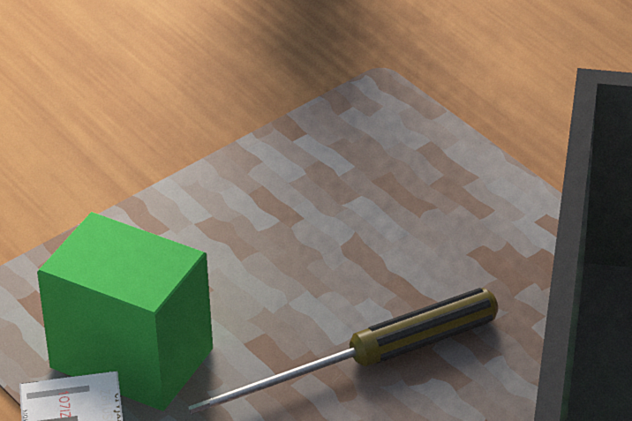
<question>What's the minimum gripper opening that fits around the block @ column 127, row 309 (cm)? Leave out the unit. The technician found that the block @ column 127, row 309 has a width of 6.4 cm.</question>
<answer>6.4</answer>
